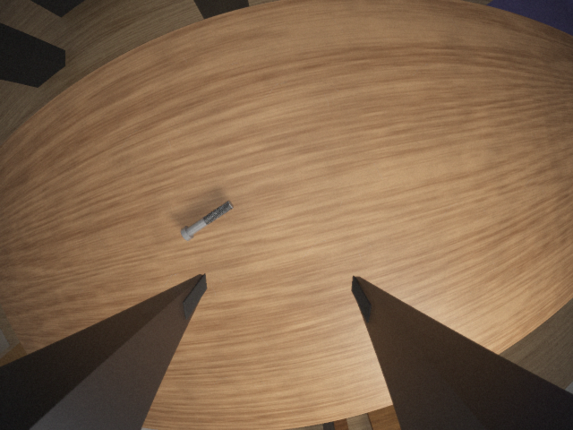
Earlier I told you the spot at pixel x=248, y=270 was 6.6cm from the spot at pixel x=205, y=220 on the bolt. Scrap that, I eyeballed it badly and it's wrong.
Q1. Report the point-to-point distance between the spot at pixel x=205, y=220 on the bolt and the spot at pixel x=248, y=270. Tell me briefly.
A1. They're about 7.3cm apart.

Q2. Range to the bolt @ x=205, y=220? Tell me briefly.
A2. 25.7cm or so.

